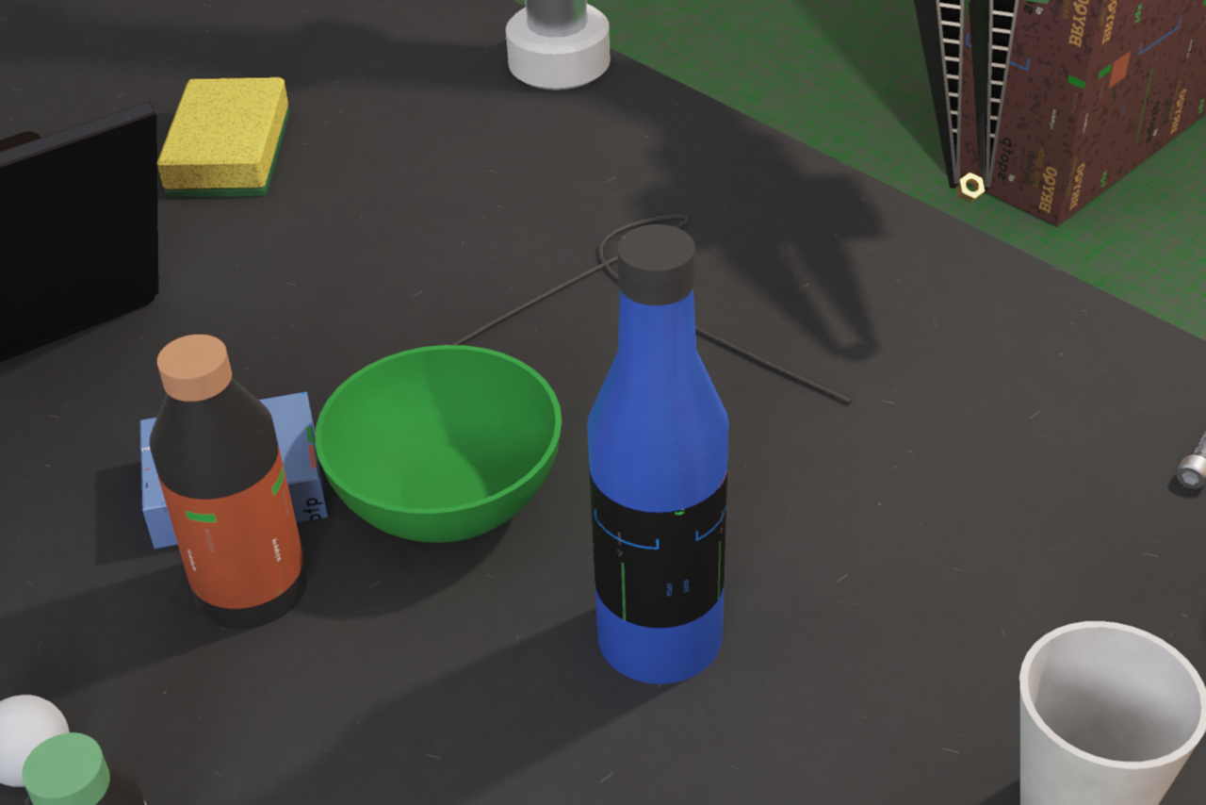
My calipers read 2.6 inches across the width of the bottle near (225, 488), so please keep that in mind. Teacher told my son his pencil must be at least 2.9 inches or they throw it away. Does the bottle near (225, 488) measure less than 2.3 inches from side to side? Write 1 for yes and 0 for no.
0

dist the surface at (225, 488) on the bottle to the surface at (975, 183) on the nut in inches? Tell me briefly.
20.6 inches

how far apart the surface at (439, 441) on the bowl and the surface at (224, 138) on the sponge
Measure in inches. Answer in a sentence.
I get 15 inches.

